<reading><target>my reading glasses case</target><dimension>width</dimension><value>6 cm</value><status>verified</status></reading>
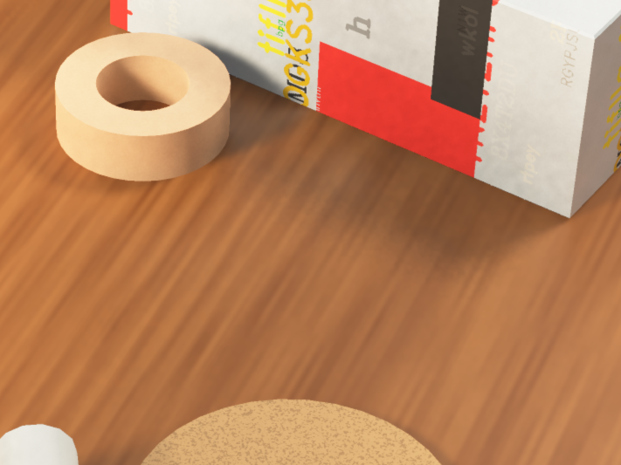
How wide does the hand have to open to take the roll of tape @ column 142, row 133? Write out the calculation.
Distance from the camera ≈ 87.6 cm
Edges: (56, 106), (229, 106)
Apparent size = 229 - 56 = 173 px
Focal length ≈ 2610 px
True size = distance from the camera × apparent size / focal length = 87.6 × 173 / 2610 = 5.8 cm
